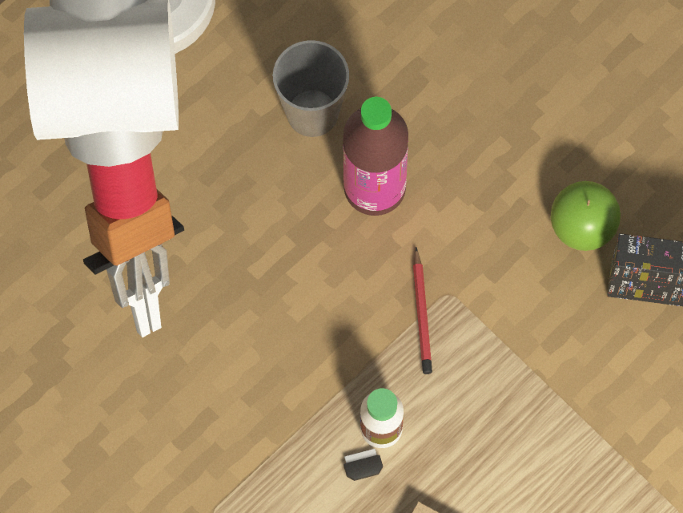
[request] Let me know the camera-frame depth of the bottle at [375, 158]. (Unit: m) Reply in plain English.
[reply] Somewhere near 2.67 m.
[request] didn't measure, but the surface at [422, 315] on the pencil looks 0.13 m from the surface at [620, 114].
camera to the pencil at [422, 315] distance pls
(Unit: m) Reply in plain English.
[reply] About 2.77 m from the camera.
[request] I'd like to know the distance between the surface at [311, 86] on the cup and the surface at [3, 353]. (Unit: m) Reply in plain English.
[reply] ~0.43 m
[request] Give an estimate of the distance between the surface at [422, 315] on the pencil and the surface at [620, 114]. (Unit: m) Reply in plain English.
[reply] About 0.31 m apart.
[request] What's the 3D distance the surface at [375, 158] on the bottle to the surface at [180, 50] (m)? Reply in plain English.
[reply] 0.31 m or so.
